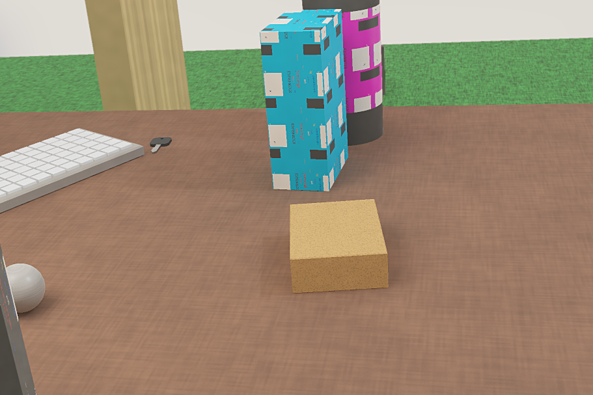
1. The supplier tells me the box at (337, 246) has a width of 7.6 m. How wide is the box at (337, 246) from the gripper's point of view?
About 7.6 centimeters, going by the photo. Is 7.6 m a typo?
